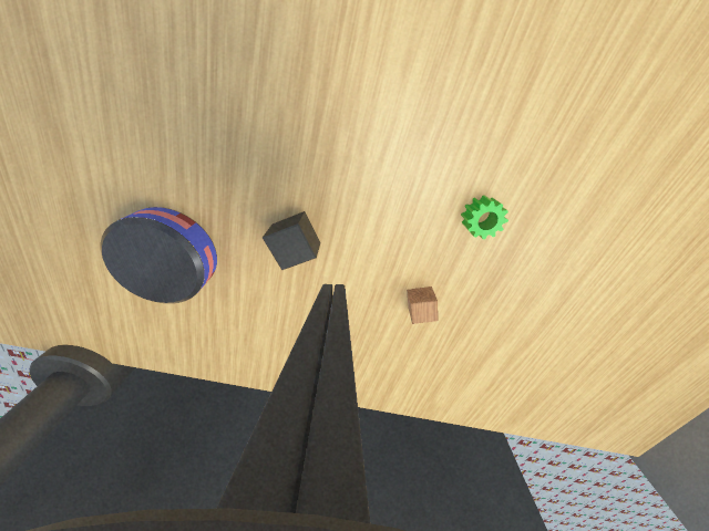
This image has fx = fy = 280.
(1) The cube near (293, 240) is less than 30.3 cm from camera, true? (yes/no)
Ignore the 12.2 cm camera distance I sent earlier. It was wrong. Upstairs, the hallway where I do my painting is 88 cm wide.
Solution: yes
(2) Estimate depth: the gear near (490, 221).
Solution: 24.5 cm
